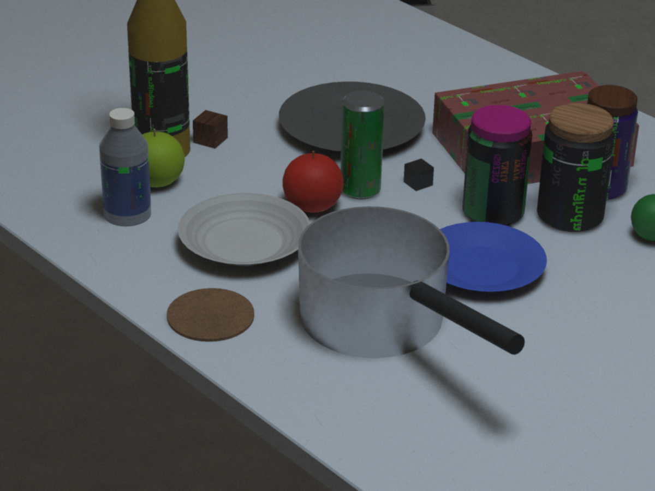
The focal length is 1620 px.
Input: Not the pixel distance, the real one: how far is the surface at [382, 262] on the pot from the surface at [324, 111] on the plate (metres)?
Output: 0.41 m
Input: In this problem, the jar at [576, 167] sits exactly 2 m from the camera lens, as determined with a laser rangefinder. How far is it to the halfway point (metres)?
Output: 1 m
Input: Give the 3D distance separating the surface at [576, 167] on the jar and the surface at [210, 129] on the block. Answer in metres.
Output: 0.51 m
